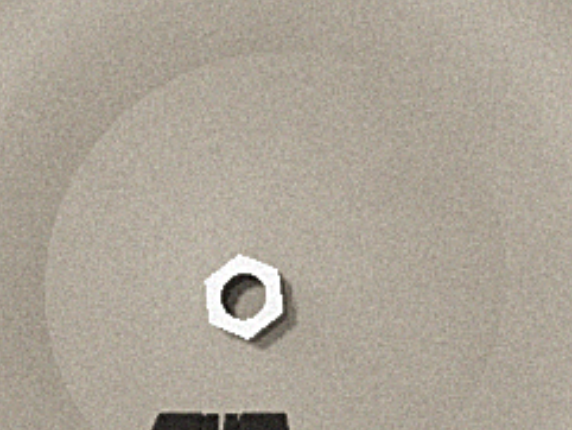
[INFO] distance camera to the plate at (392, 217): 23 centimeters
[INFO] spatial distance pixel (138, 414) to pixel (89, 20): 11 centimeters
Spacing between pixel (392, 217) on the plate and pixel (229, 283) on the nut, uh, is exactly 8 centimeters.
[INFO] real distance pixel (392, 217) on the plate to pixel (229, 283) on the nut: 8 centimeters
